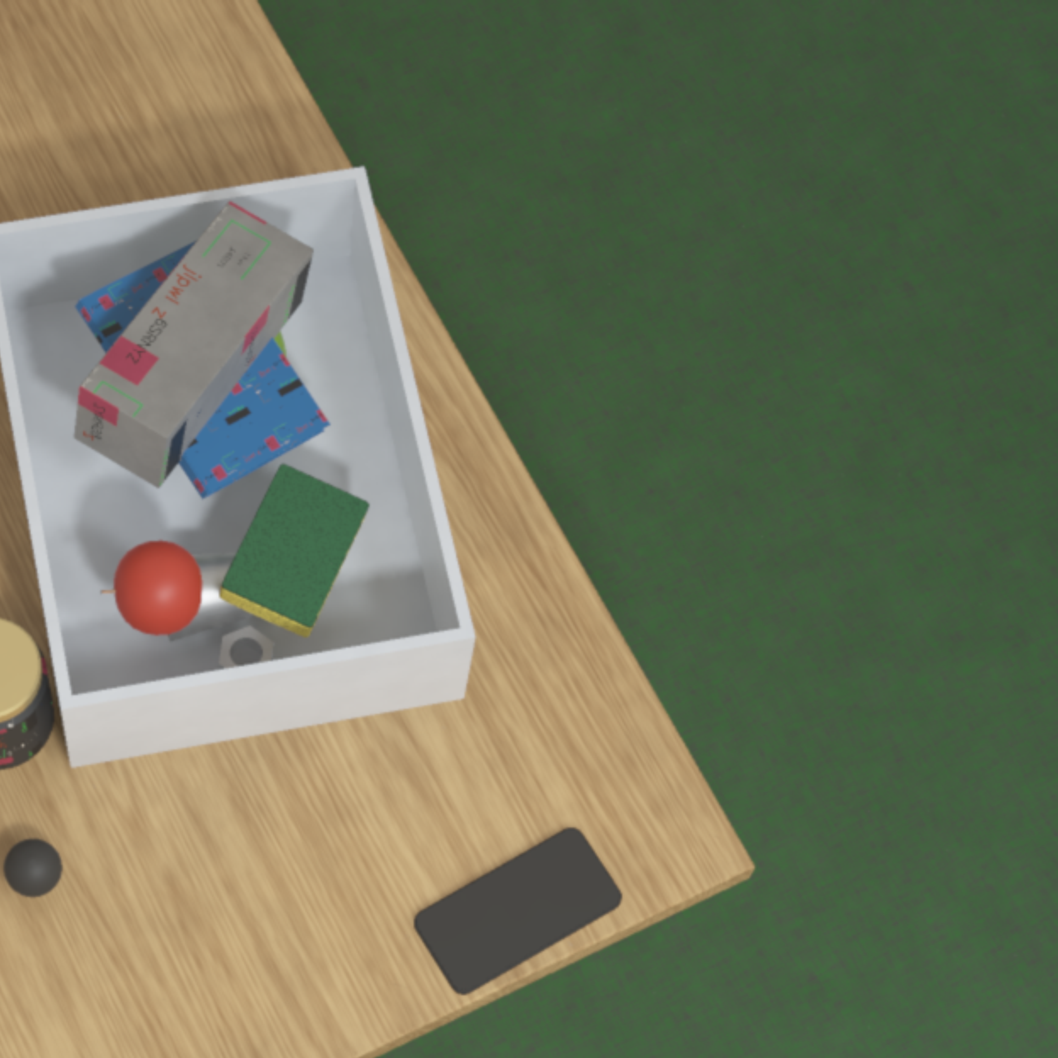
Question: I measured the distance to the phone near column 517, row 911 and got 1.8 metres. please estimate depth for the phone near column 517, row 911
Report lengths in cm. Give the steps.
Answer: Distance = 180.0 cm, as given
So the depth is 180.0 cm.
